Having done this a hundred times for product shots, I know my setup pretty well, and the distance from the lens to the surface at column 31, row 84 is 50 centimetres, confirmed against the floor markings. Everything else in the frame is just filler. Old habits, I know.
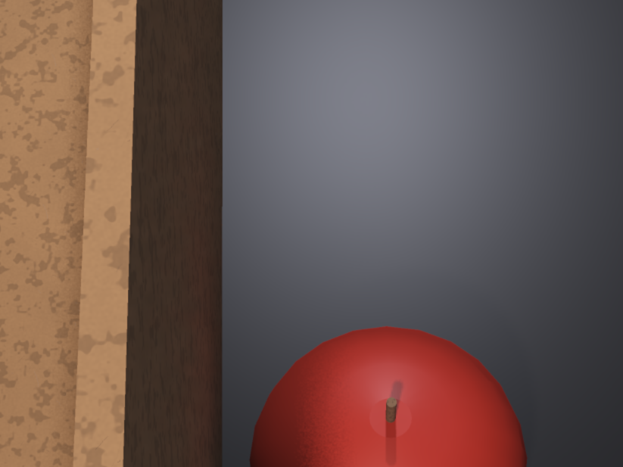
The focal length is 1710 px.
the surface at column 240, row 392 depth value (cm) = 46
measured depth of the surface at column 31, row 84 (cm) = 50
